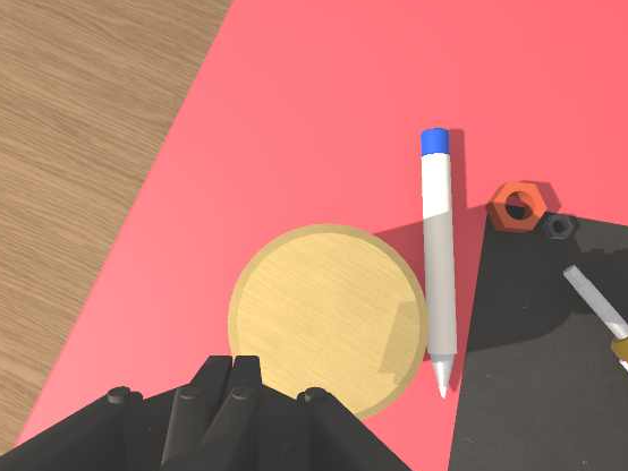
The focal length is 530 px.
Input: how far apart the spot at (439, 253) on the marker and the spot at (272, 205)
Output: Straight line: 97 mm.
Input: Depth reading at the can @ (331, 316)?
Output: Roughly 191 mm from the viewpoint.
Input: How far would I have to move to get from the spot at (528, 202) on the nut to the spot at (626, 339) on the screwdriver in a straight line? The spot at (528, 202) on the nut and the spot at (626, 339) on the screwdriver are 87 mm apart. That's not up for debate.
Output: According to the information above, 87 mm.
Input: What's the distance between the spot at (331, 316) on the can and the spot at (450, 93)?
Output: It comes to 184 mm.
